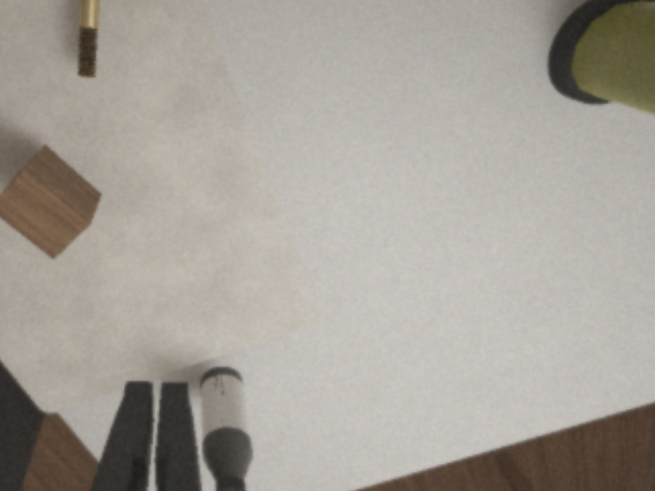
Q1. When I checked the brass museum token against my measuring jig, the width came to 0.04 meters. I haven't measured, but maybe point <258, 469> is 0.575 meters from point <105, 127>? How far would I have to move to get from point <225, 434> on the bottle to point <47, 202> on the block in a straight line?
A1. 0.289 meters

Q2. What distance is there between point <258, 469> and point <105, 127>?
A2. 0.503 meters

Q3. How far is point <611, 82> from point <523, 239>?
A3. 0.185 meters

